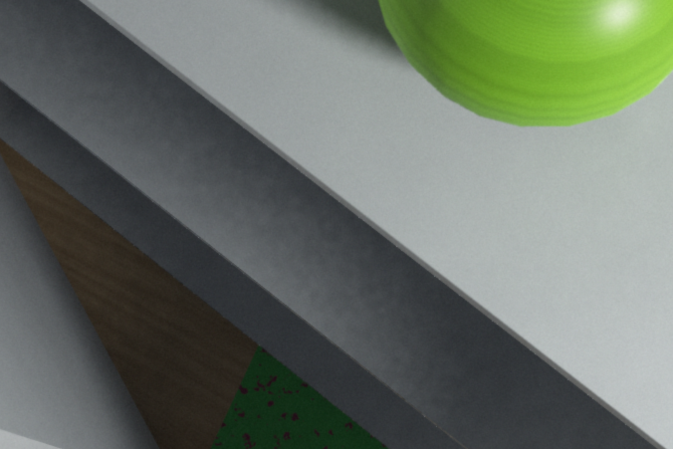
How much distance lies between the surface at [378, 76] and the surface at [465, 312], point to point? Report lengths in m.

0.243

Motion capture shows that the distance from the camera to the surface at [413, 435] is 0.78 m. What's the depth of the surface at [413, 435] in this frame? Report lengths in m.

0.78

